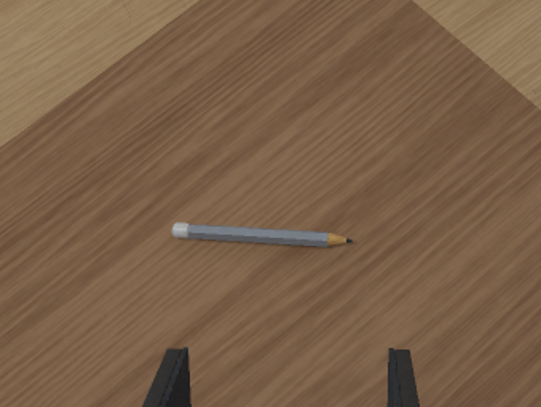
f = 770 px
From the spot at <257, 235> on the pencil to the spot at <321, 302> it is 4.2 centimetres.
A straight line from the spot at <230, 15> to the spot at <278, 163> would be 9.6 centimetres long.
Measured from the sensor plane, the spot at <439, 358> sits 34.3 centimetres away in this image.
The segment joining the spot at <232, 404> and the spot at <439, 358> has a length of 9.6 centimetres.
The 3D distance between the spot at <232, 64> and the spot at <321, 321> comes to 15.4 centimetres.
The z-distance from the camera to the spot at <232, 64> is 42.6 centimetres.
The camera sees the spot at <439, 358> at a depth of 34.3 centimetres.
